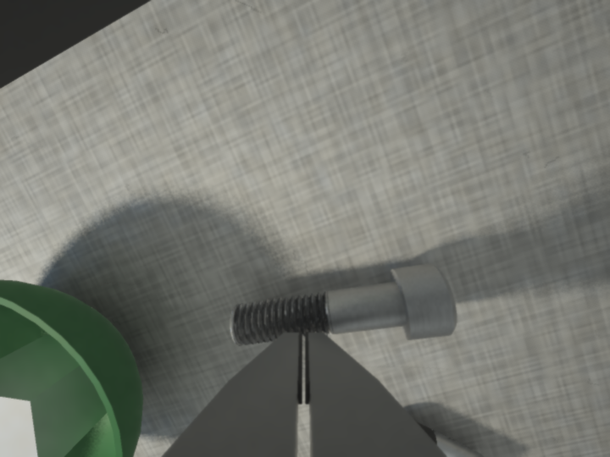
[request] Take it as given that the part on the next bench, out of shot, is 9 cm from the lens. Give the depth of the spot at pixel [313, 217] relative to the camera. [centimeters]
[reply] 13
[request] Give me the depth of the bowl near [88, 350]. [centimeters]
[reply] 10.7
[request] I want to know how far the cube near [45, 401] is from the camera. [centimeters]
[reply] 11.5
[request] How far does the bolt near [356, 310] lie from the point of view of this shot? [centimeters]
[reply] 11.1
